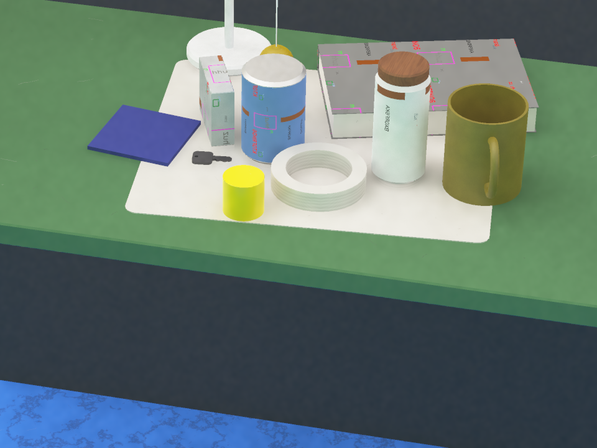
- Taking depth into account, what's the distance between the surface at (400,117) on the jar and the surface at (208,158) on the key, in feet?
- 0.8 ft
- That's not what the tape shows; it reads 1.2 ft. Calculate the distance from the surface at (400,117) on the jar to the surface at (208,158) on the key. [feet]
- 1.2 ft
